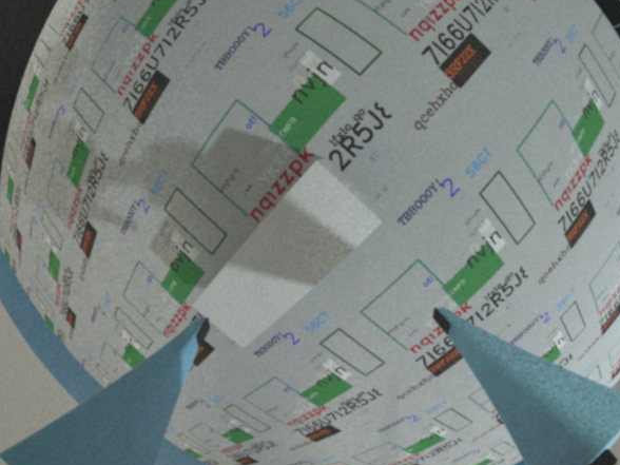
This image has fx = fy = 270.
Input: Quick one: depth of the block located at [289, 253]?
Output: Approximately 120mm.
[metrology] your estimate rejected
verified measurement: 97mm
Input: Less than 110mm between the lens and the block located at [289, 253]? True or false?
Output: True.
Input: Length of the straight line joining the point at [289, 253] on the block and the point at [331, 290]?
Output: 55mm
